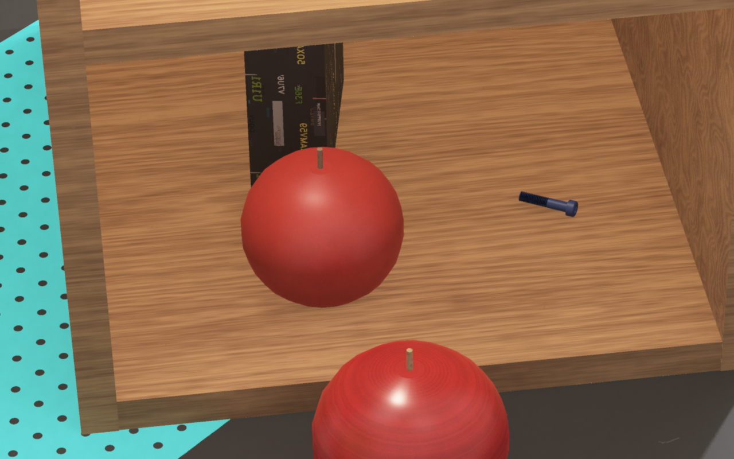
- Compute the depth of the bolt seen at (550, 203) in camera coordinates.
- ~1.39 meters
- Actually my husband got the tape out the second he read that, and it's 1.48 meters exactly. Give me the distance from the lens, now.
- 1.48 meters
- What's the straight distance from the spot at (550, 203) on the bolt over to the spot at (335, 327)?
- ~0.14 meters
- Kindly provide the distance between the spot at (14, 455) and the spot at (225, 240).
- ~0.17 meters
